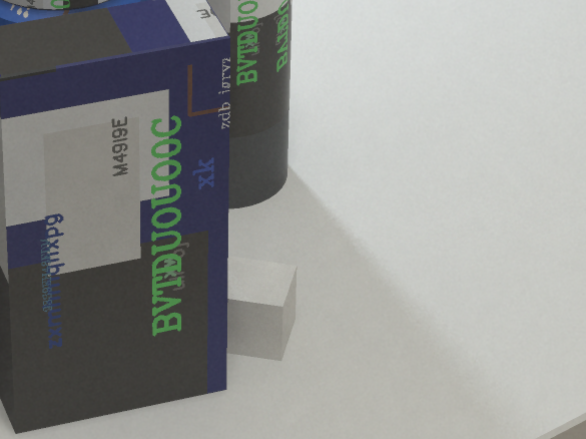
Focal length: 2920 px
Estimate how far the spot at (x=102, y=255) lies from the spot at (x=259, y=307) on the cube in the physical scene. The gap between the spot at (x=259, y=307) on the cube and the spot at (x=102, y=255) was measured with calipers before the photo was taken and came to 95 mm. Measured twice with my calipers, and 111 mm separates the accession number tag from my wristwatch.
95 mm

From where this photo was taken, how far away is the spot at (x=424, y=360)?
about 1259 mm

